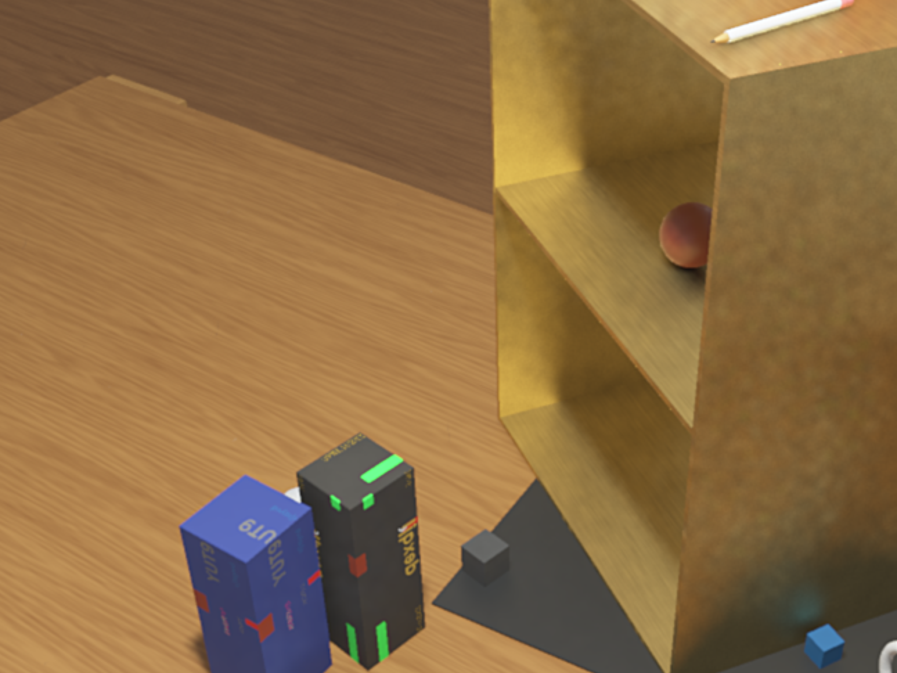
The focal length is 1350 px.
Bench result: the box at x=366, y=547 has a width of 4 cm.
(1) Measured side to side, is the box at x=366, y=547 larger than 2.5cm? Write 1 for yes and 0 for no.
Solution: 1
